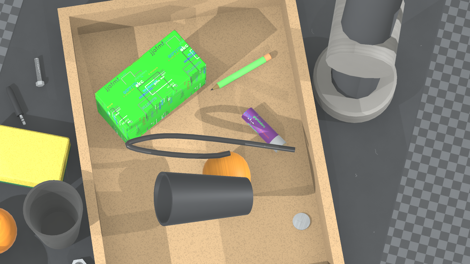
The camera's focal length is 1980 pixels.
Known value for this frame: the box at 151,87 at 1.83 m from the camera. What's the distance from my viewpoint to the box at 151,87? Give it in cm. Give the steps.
Depth = 183.0 cm (from the question)
So the depth is 183.0 cm.
